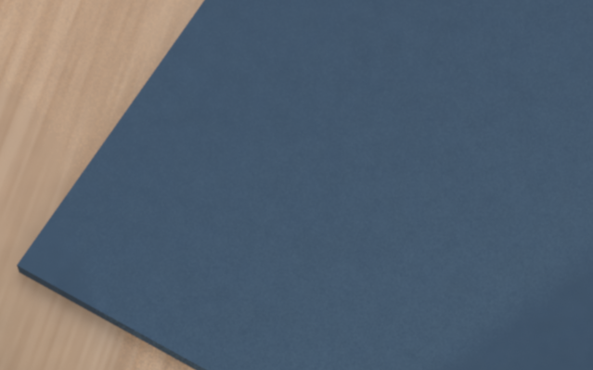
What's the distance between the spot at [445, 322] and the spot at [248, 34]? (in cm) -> 6.1 cm
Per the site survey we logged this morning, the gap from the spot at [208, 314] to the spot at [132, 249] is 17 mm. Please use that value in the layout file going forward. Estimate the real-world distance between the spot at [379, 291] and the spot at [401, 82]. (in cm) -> 3.8 cm
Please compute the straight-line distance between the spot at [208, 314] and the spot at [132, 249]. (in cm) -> 1.7 cm
